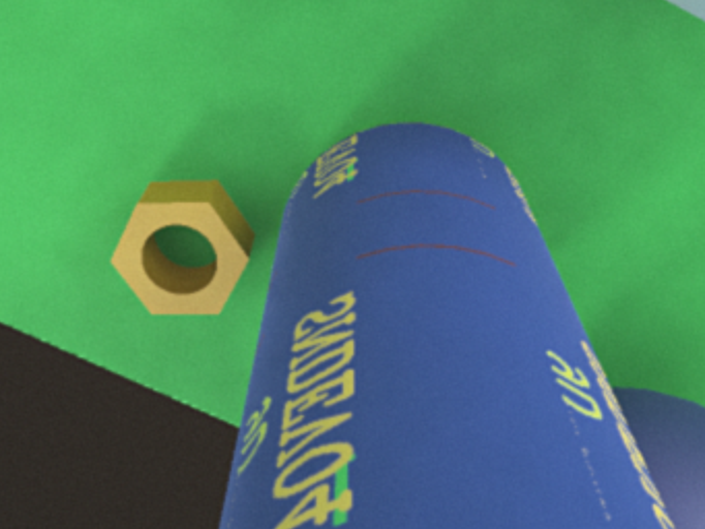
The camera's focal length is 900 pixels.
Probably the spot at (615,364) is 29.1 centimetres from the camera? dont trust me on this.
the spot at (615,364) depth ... 21.3 centimetres.
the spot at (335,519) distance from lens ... 8 centimetres.
